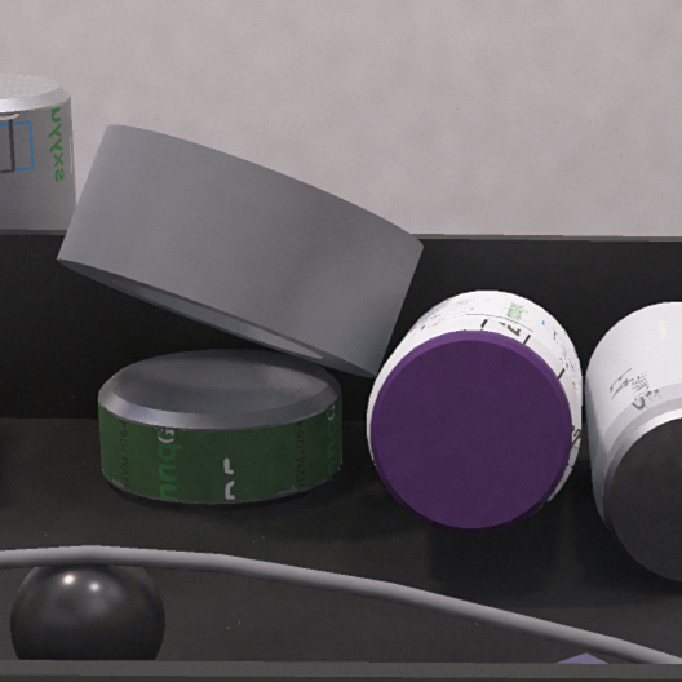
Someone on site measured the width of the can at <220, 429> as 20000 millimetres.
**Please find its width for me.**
I think there's been a mix-up: it looks like 83 millimetres, not 20000 millimetres.

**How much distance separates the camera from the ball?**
About 634 millimetres.

